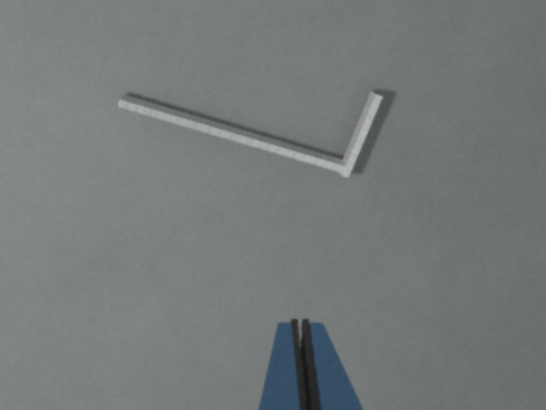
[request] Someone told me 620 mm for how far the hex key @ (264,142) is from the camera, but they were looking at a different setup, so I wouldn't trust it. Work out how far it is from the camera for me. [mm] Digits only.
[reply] 239
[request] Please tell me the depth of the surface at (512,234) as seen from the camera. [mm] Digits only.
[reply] 264
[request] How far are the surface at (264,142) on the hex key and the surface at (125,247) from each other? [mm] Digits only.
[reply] 66
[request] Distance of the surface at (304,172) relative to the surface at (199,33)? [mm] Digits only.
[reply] 59
